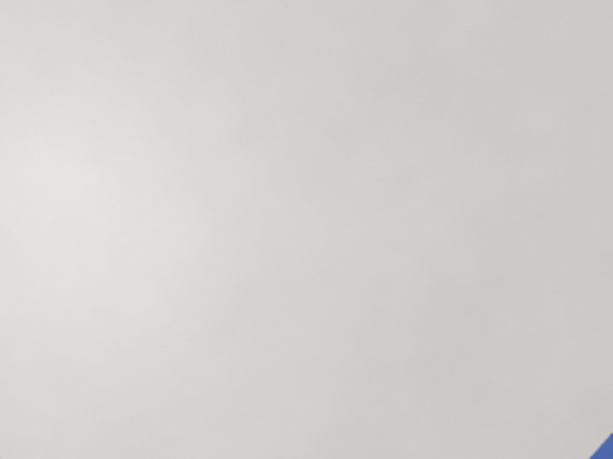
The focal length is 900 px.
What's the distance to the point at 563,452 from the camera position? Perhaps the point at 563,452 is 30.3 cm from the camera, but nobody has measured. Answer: 40.6 cm
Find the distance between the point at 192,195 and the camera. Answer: 33.7 cm
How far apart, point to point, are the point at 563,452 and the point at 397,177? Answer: 15.8 cm
